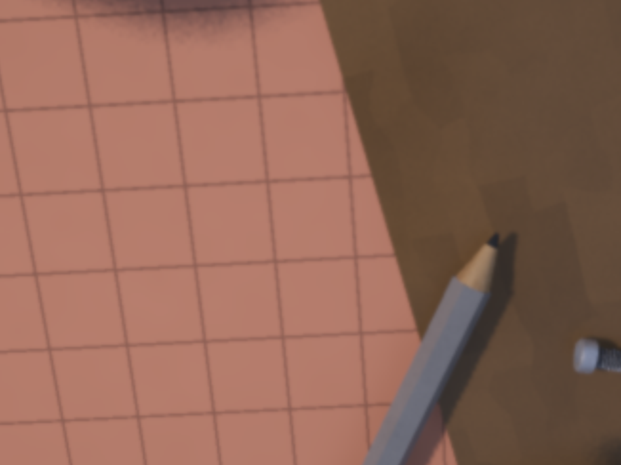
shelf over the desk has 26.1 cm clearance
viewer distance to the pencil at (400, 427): 19.1 cm
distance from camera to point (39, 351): 20.5 cm
